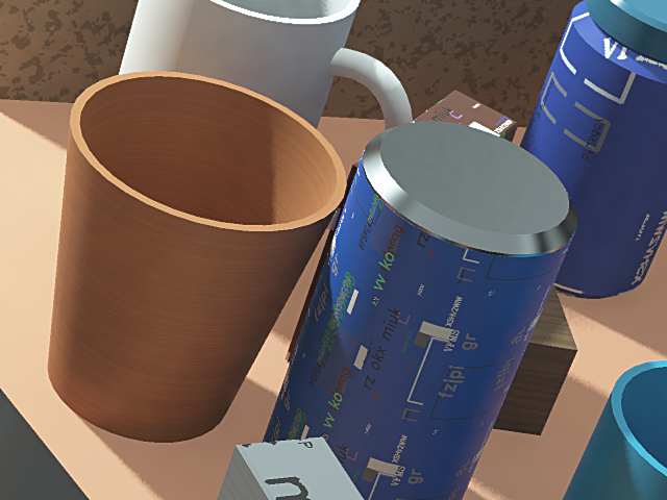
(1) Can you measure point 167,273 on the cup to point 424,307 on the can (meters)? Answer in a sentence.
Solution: It comes to 0.078 meters.
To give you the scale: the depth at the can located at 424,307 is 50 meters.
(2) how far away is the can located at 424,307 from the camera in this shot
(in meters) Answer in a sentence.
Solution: It looks closer to 0.609 meters, so I'd double-check that 50 meters.
